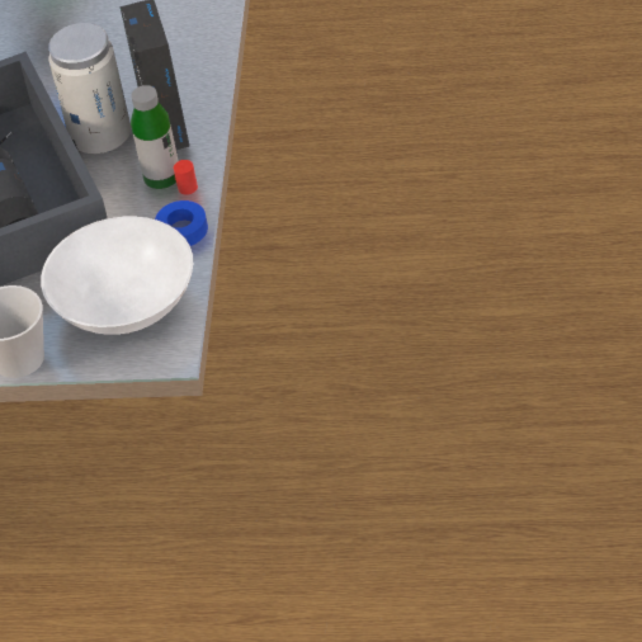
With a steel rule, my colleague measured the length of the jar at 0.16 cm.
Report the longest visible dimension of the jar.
That 0.16 cm doesn't fit this picture. I'd estimate 0.16 m.
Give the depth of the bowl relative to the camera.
3.01 m
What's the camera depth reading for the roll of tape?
3.06 m
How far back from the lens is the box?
3.06 m
